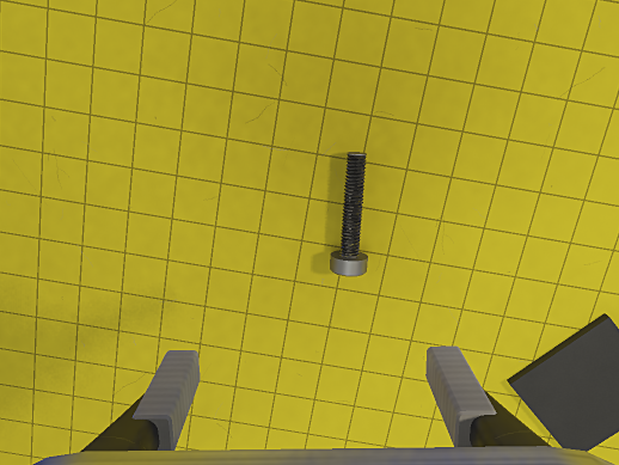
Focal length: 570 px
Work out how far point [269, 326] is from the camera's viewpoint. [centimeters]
~24.6 cm
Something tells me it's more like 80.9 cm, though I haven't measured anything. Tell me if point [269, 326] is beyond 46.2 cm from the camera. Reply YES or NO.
NO
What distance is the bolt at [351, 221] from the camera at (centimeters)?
~22.2 cm
